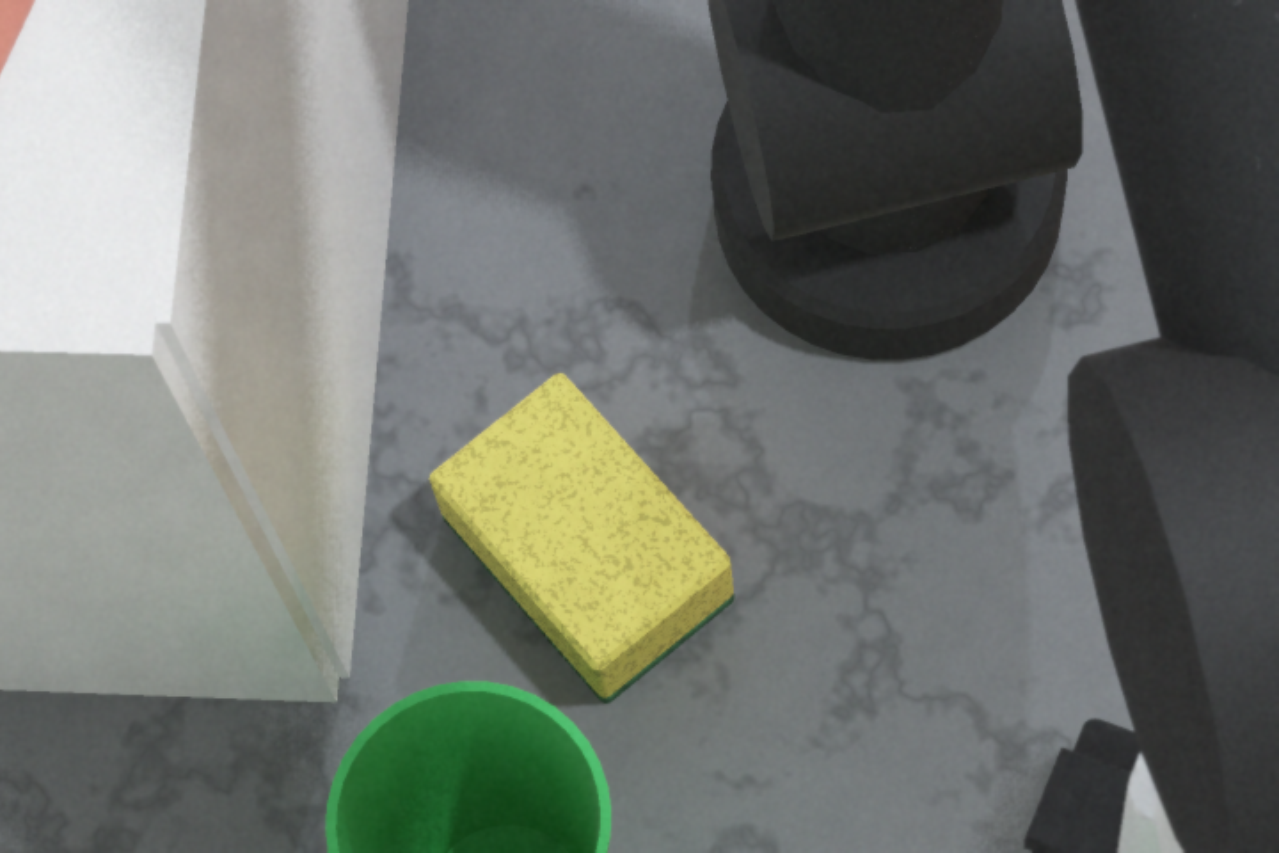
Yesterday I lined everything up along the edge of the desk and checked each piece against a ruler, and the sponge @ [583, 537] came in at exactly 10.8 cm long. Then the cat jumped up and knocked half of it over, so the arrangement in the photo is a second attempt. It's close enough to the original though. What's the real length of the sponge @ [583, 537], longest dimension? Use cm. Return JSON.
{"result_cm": 10.8}
